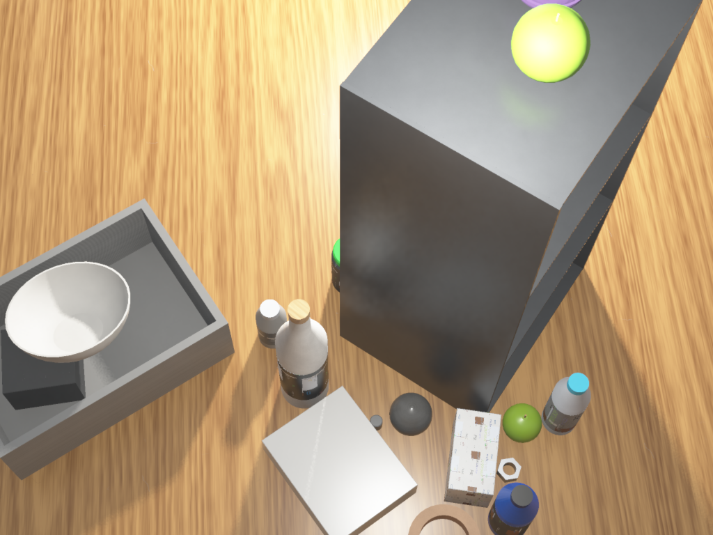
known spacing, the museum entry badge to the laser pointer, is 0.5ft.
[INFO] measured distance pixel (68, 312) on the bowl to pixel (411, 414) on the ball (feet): 1.8
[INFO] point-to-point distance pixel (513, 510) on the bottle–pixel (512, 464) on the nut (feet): 0.5
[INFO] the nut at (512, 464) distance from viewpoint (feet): 5.7
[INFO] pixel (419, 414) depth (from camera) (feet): 5.6
